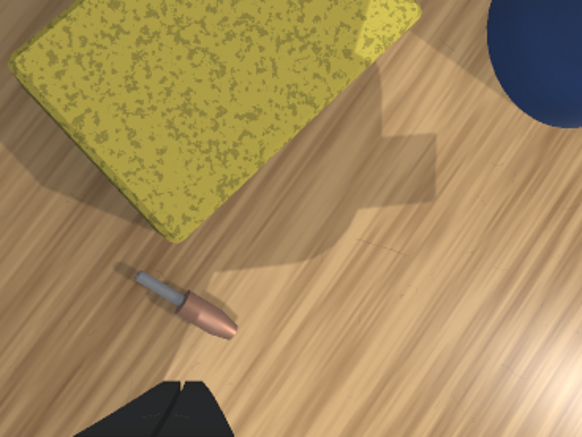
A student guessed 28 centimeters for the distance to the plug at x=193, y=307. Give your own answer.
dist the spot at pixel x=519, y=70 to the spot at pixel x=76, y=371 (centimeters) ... 19.1
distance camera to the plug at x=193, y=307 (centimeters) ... 20.7
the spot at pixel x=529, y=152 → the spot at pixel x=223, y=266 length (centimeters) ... 13.1
